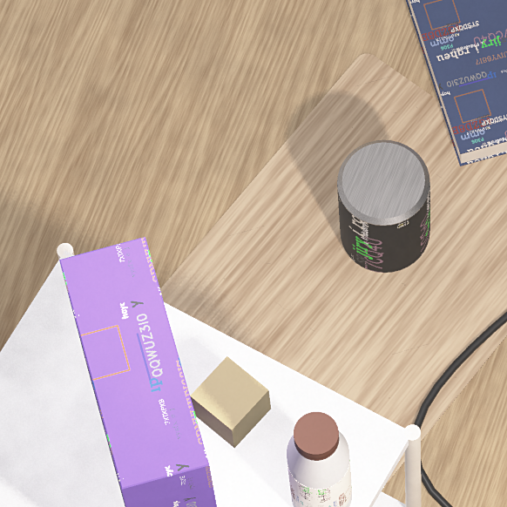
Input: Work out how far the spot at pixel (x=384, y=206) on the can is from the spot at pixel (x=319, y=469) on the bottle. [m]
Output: around 0.49 m
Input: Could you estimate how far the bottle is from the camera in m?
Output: around 2.35 m
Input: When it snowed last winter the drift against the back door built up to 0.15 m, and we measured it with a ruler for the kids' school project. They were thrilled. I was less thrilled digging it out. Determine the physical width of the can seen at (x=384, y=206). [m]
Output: around 0.07 m
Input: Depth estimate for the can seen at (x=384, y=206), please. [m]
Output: around 2.8 m
